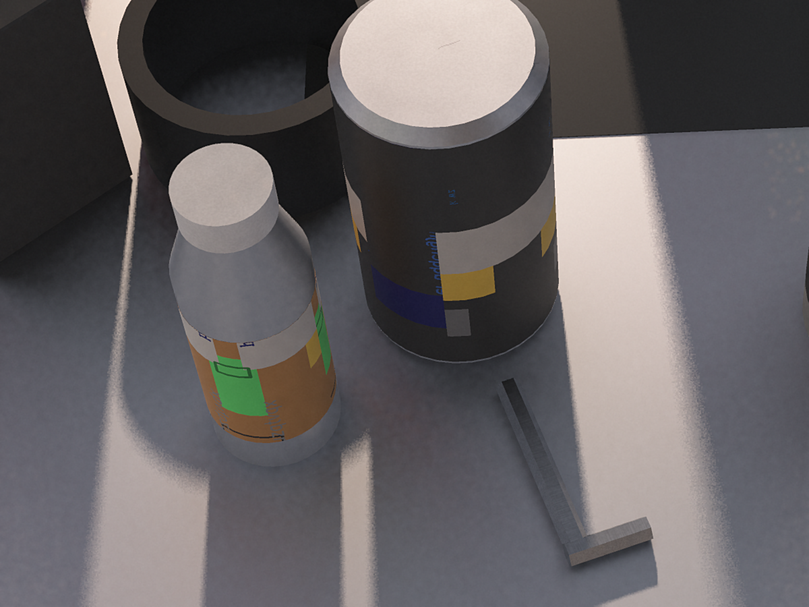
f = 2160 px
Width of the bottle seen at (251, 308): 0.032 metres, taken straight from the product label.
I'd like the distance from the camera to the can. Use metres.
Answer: About 0.48 metres
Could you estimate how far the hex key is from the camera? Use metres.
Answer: About 0.518 metres
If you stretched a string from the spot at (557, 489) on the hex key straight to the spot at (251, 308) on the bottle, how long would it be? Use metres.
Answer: About 0.091 metres
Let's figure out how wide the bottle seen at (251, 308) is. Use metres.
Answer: 0.032 metres
